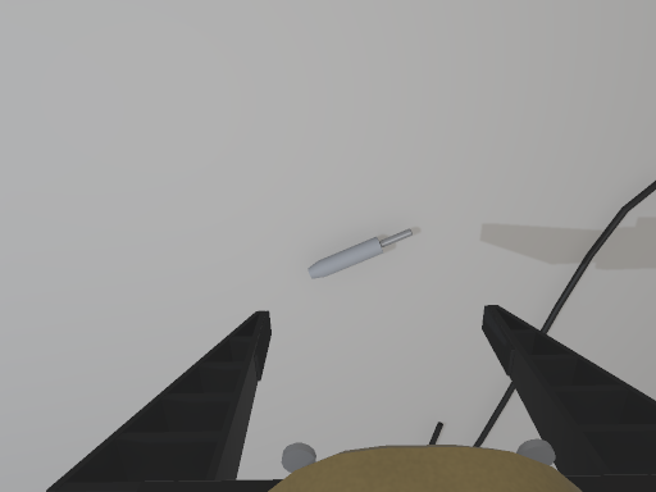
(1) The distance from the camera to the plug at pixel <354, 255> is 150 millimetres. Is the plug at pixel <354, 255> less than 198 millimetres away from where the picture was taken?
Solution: Yes
